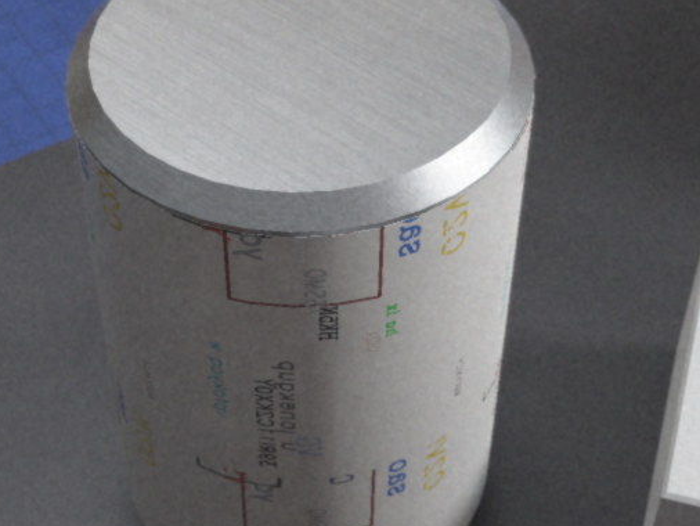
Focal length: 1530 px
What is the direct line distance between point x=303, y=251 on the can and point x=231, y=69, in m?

About 0.034 metres apart.

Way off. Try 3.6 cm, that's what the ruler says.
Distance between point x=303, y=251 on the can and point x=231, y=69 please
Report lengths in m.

Based on your figure, 0.036 metres.

